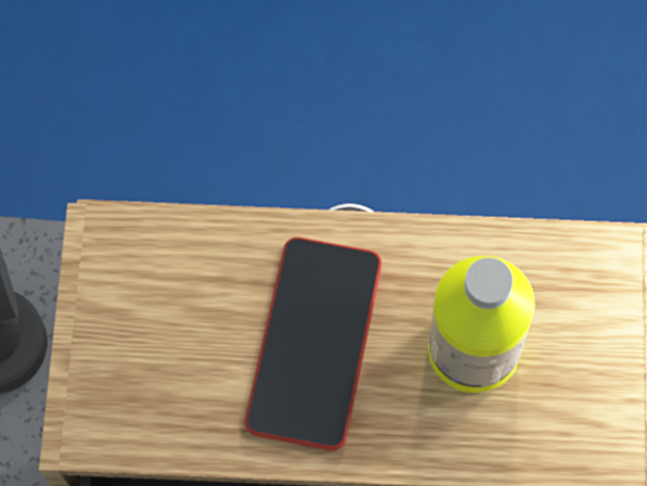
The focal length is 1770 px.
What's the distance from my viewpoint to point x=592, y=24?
Approx. 2.977 meters
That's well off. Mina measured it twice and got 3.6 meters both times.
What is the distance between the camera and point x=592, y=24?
3.6 meters
